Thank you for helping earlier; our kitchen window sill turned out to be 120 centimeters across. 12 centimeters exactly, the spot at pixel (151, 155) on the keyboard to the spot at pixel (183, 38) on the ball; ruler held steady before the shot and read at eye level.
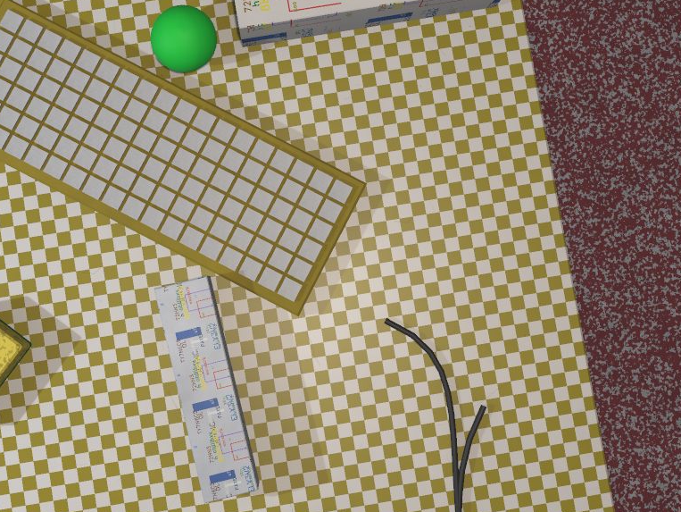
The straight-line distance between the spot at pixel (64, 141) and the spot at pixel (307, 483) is 41 centimeters.
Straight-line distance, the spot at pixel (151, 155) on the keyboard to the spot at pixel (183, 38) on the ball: 12 centimeters.
